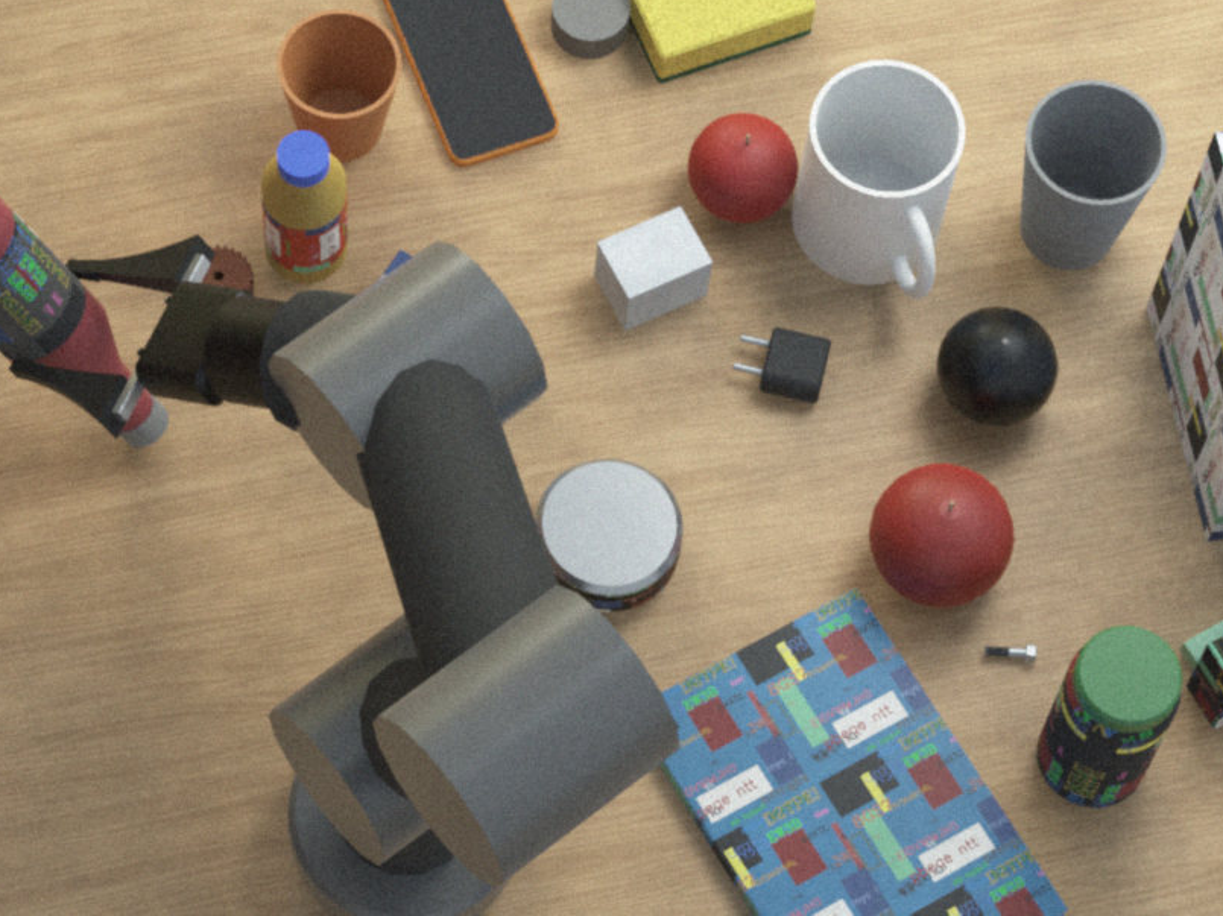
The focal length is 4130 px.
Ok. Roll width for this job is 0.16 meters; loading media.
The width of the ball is 0.07 meters.
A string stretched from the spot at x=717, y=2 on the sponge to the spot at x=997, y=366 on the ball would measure 0.3 meters.
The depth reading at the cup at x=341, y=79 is 2.51 meters.
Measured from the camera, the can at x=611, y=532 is 2.36 meters away.
